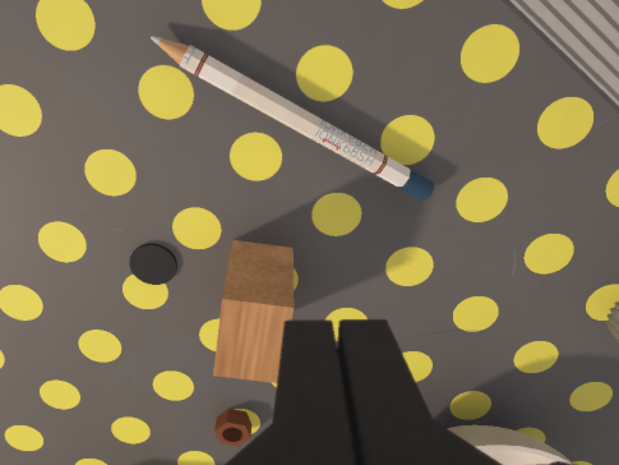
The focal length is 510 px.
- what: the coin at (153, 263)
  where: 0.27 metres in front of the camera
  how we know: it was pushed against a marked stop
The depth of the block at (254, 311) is 0.23 metres.
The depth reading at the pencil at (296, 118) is 0.224 metres.
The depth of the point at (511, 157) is 0.249 metres.
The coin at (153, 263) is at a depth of 0.27 metres.
